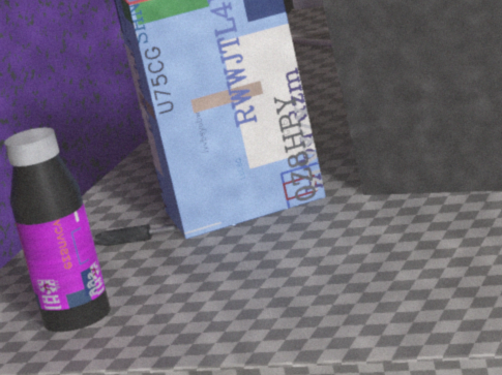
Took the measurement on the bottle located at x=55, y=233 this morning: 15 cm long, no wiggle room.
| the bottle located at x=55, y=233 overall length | 15 cm |
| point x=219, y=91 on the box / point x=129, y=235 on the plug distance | 14 cm |
